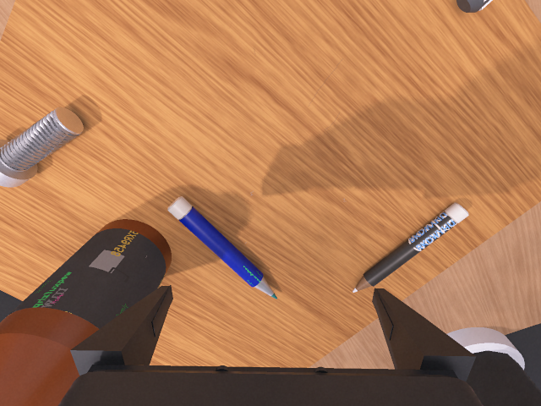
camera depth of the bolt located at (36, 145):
186 mm.
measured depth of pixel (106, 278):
178 mm.
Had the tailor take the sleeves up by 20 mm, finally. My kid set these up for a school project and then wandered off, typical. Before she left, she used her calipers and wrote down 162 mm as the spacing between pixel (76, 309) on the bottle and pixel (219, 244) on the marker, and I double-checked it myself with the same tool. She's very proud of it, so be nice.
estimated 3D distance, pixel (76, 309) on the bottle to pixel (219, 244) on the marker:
162 mm.
